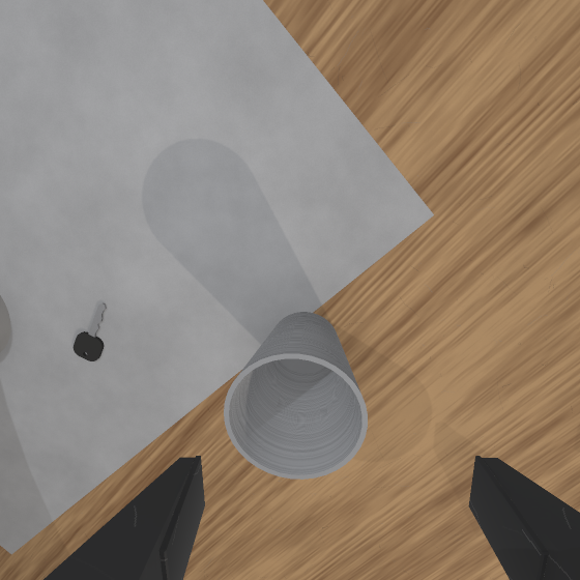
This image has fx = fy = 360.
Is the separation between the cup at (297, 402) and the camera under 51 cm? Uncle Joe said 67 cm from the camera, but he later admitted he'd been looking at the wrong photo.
yep
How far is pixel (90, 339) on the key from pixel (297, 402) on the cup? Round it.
19 cm
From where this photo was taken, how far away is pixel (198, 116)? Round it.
26 cm
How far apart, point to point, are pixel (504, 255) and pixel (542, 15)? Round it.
15 cm
